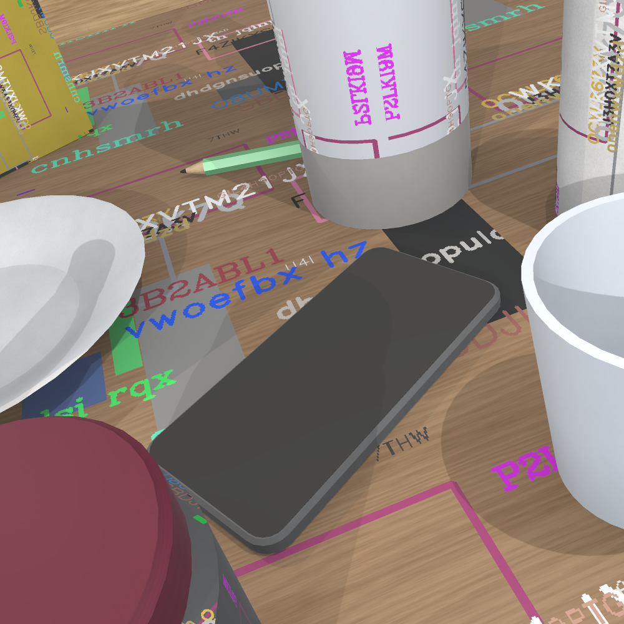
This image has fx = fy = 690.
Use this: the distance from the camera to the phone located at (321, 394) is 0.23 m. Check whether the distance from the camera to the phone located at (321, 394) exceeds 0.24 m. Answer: No.
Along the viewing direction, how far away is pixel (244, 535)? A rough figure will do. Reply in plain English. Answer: 0.2 m.
